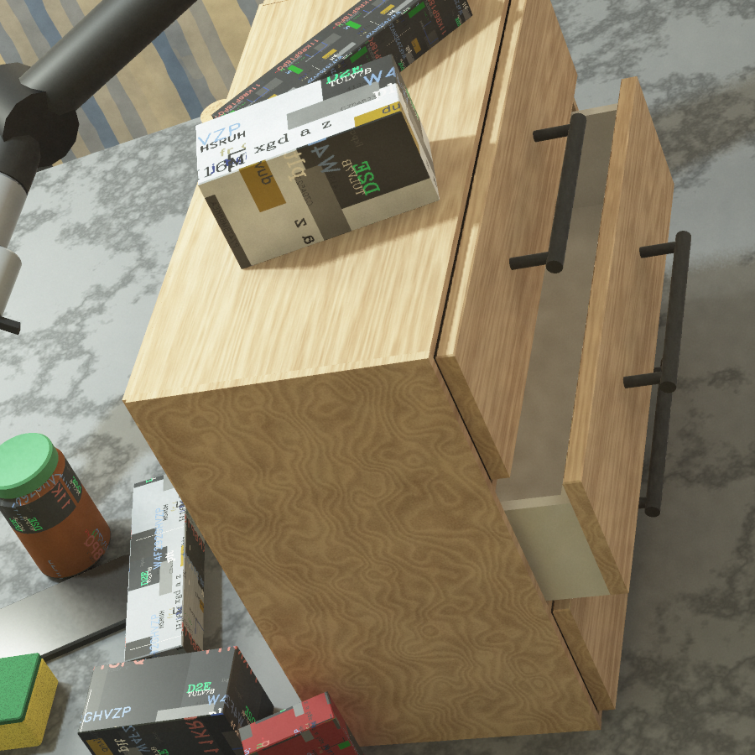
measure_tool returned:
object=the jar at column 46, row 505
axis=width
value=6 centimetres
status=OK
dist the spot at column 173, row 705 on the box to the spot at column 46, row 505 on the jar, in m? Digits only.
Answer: 0.24
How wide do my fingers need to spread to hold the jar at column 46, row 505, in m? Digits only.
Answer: 0.06
